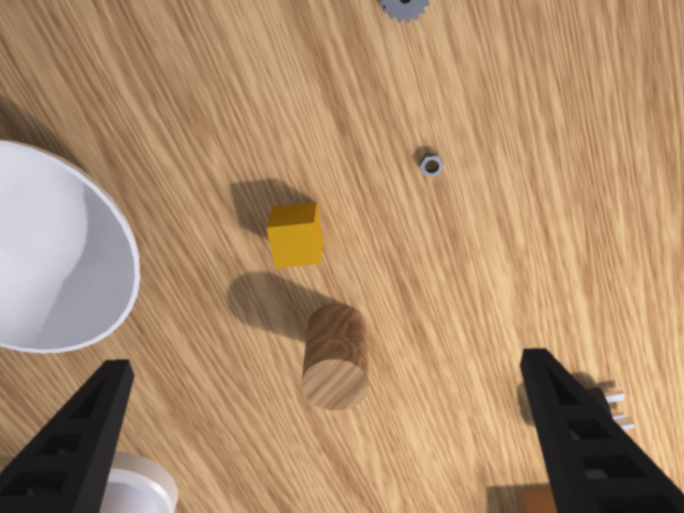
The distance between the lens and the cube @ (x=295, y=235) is 39.2 cm.
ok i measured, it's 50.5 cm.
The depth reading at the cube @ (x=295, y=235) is 50.5 cm.
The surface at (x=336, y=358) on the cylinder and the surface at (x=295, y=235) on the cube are 10.4 cm apart.
